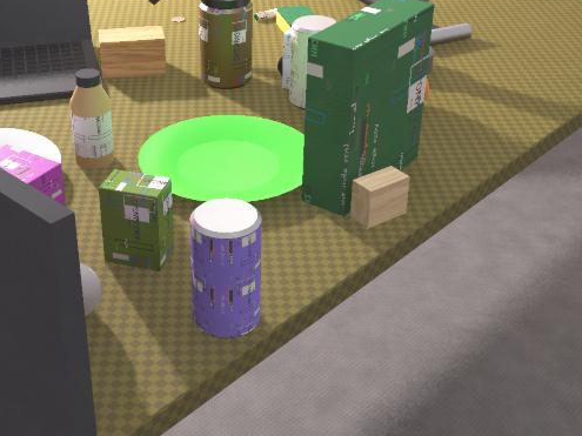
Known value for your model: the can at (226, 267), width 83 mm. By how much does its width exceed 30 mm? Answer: 53 mm
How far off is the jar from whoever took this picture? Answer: around 1735 mm
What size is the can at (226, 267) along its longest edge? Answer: around 174 mm
